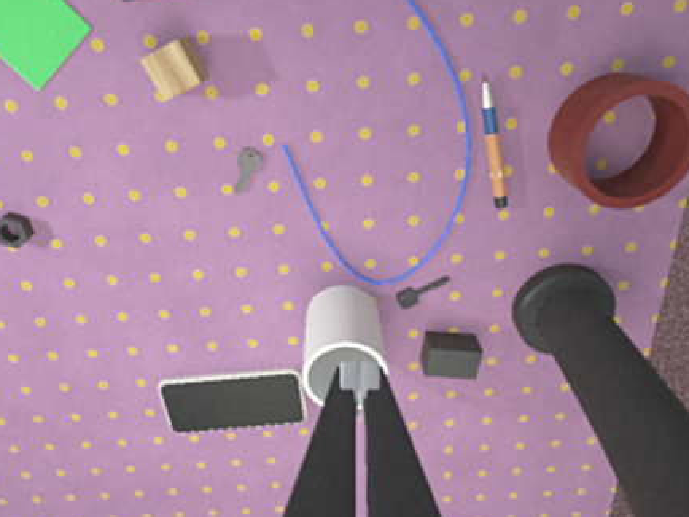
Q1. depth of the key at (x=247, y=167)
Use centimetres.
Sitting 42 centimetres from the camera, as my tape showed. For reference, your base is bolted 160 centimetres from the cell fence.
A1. 42 cm

